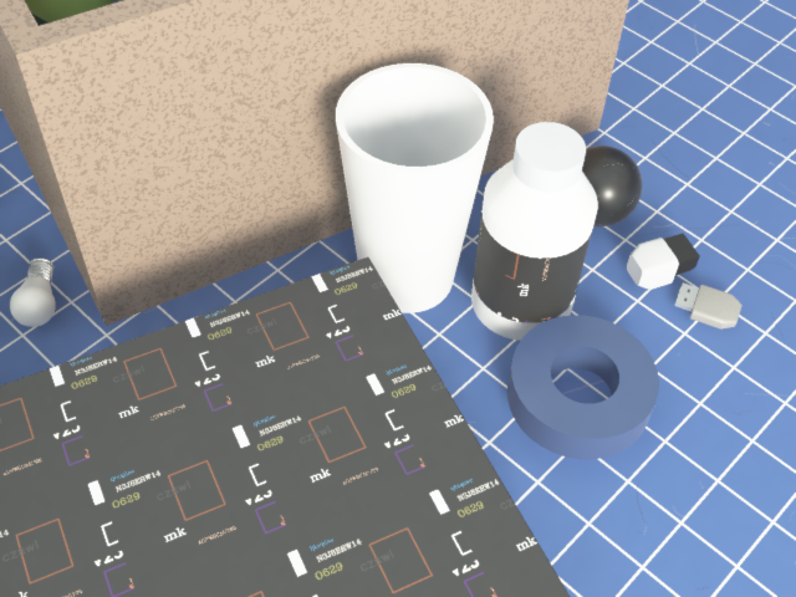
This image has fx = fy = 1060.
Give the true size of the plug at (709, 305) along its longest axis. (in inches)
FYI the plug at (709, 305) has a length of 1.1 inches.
1.1 inches, as you mentioned.
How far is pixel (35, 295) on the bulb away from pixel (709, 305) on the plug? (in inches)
11.8 inches
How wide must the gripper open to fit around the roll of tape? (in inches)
2.4 inches
